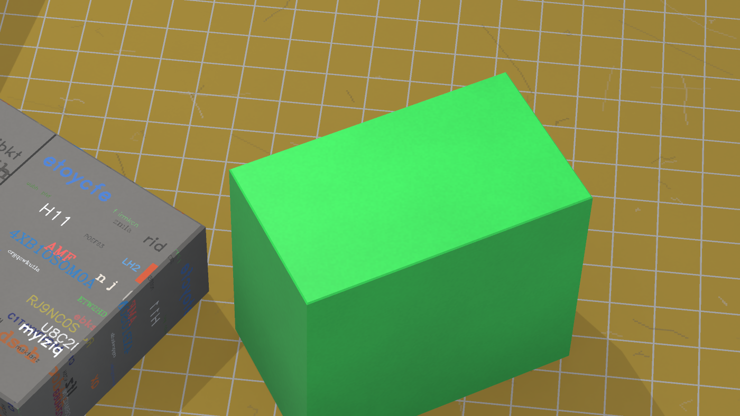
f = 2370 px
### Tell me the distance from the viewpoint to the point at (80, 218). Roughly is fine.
22 inches

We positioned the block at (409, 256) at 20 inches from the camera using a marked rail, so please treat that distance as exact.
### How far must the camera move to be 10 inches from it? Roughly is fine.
10 inches

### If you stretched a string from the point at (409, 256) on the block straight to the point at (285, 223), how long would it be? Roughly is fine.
1 inch

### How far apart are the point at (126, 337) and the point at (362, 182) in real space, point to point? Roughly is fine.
3 inches

